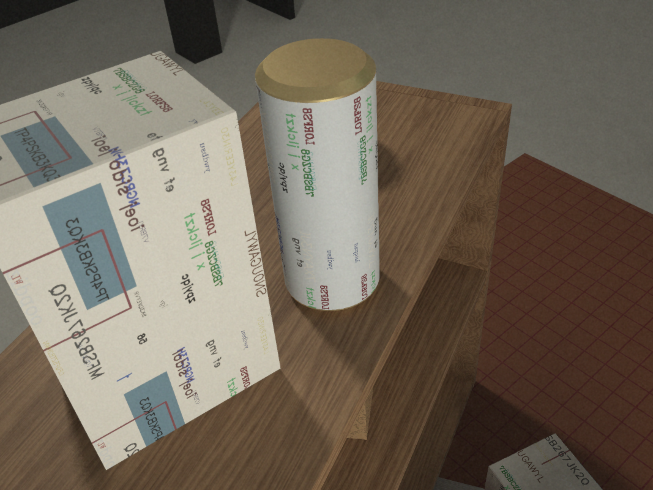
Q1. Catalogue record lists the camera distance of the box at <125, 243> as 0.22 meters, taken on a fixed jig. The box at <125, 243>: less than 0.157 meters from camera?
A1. no

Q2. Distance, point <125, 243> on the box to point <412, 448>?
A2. 0.282 meters

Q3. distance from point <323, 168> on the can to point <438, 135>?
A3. 0.187 meters

